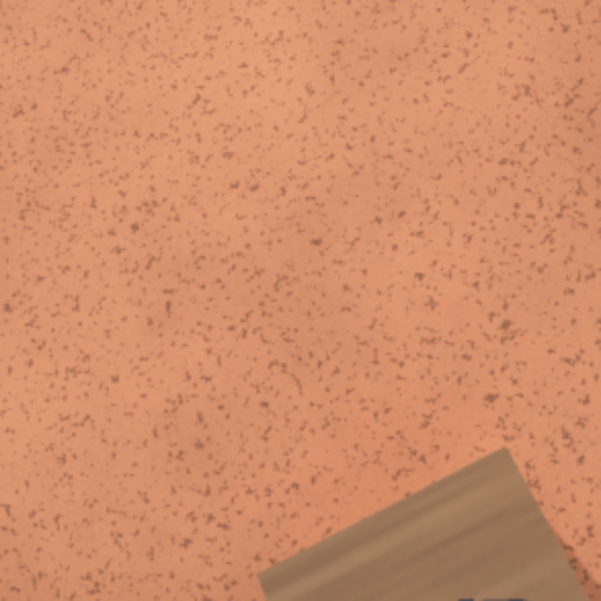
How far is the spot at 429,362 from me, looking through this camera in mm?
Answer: 201
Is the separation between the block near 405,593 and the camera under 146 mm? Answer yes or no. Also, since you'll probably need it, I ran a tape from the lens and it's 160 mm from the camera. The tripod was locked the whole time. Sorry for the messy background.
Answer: No
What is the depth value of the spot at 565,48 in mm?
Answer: 222
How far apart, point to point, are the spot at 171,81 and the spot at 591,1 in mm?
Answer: 98
